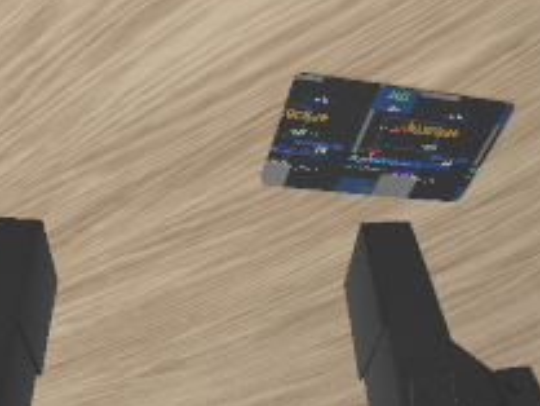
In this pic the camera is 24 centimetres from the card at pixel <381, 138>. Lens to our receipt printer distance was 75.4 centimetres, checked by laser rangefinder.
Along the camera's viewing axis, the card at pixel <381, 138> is 24 centimetres out.
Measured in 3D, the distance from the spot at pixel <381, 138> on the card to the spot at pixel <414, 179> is 3 centimetres.
